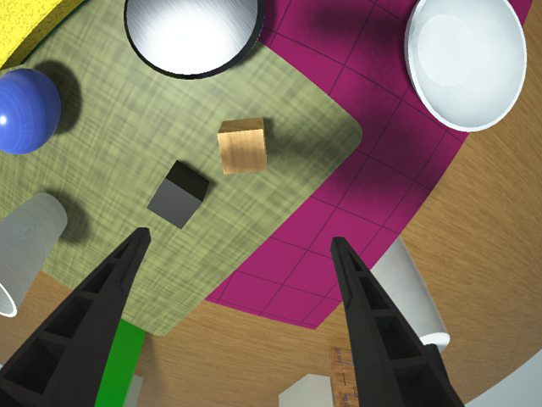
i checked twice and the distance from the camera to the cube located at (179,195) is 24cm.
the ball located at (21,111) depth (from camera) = 16cm
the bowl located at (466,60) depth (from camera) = 21cm
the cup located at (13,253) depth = 20cm
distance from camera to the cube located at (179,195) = 24cm
